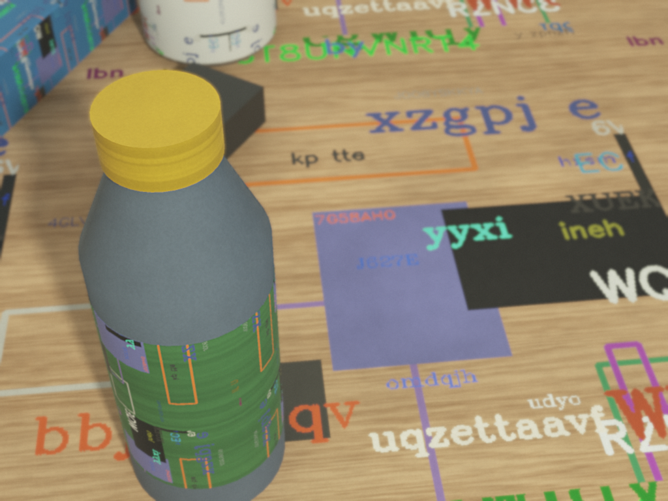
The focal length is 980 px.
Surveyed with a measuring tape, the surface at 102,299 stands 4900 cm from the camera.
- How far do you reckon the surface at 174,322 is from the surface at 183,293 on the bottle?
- 0.9 cm
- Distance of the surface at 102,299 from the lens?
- 4900 cm can't be right. It looks like about 24.6 cm.
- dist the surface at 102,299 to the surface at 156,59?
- 26.2 cm
